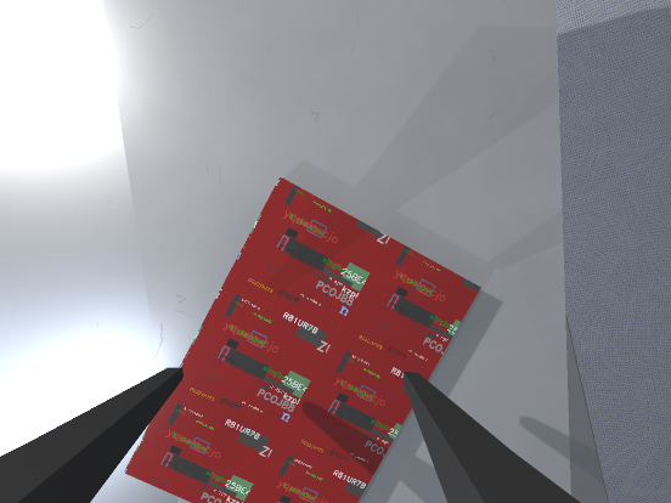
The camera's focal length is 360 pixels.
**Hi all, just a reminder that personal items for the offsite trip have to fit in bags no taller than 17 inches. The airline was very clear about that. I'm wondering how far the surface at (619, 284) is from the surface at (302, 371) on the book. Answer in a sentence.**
The 3D distance between the surface at (302, 371) on the book and the surface at (619, 284) comes to 55.1 inches.

